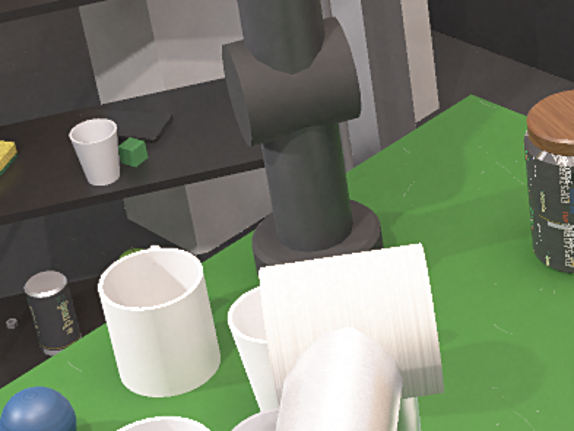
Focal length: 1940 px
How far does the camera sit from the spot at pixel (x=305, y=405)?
91.2 cm

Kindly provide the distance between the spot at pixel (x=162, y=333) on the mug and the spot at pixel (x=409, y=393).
50.8 cm

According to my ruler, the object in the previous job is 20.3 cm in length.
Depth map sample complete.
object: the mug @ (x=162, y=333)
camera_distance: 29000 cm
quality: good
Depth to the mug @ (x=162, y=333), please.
I think there's been a mix-up: it looks like 144.7 cm, not 29000 cm.

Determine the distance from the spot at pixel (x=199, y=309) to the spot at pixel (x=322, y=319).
52.5 cm

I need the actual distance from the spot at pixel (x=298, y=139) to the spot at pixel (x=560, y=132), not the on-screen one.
19.9 cm

